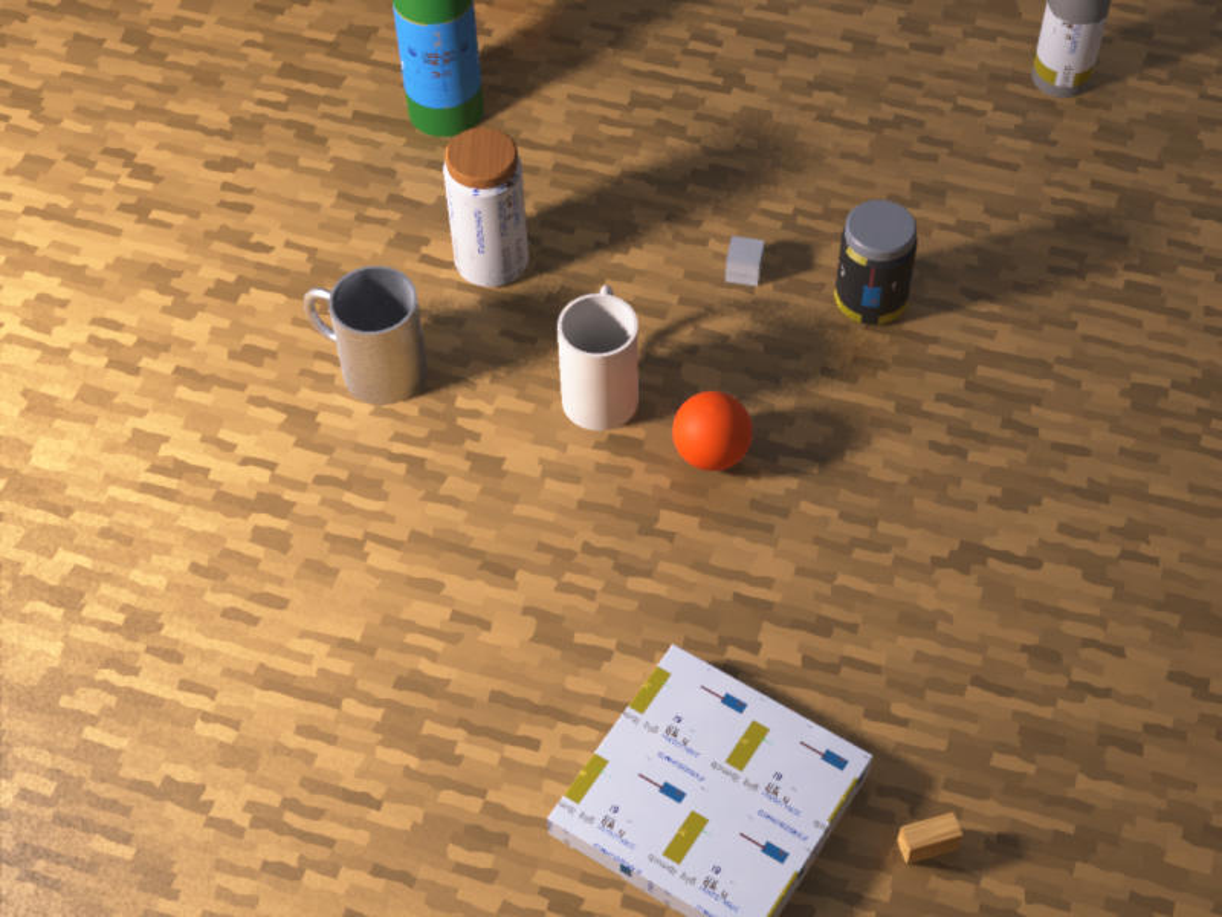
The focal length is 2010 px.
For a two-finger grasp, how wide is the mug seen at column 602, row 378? ~0.07m
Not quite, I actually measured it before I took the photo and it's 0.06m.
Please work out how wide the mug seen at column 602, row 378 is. 0.06m
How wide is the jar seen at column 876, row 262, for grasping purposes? ~0.06m
